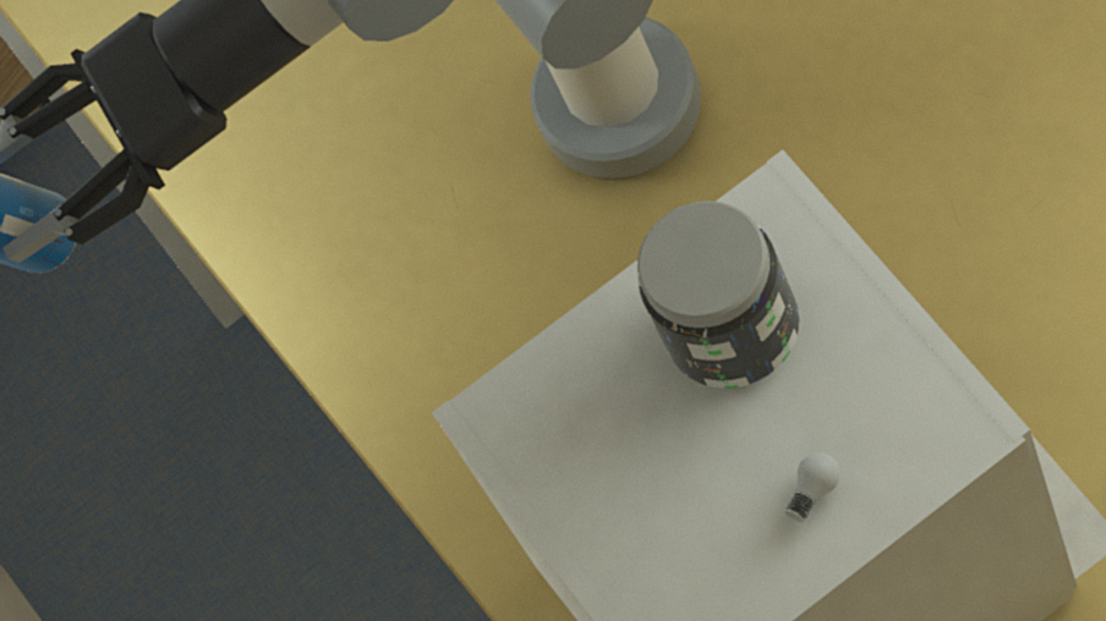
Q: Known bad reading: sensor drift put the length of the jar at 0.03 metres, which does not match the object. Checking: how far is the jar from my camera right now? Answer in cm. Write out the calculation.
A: Actual span ≈ 12.0 cm
Edges: (675, 209), (760, 379)
Span in the image = √((760 - 675)² + (379 - 209)²) = 190 px
Focal length ≈ 3600 px
Depth = focal length × actual span / span in the image = 3600 × 12.0 / 190 = 227.4 cm
